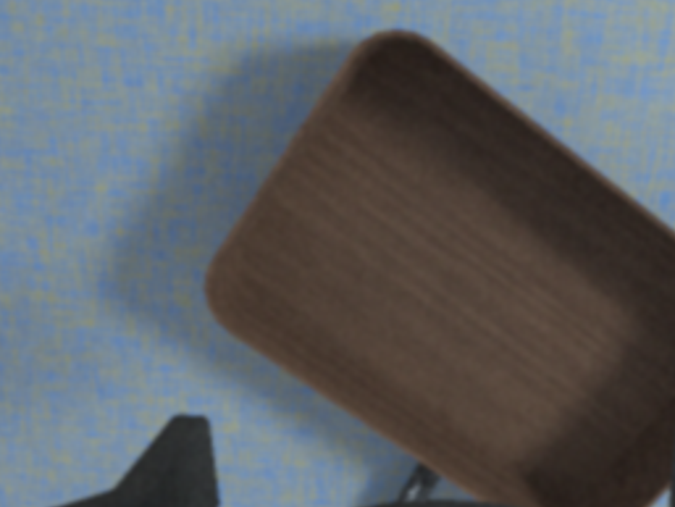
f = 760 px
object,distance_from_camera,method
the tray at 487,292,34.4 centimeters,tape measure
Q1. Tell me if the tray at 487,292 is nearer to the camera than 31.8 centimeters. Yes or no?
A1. No

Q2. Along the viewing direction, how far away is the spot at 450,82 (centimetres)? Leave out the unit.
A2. 32.6

